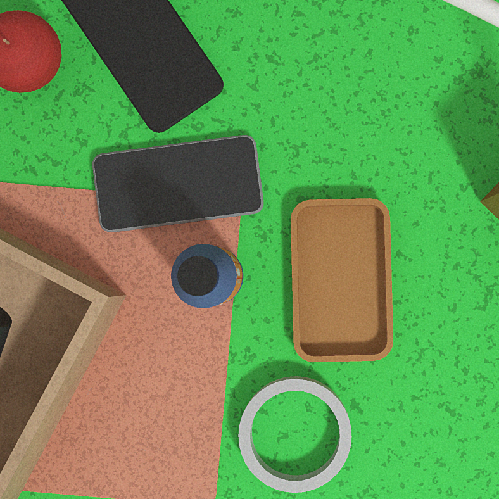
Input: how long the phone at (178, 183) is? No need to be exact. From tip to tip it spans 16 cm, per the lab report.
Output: From what you told me, 16 cm.
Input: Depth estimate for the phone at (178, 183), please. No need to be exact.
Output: The depth is 96 cm.
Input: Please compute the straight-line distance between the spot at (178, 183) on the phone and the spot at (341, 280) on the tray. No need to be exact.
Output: Straight line: 18 cm.
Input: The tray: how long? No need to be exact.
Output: 15 cm end to end.
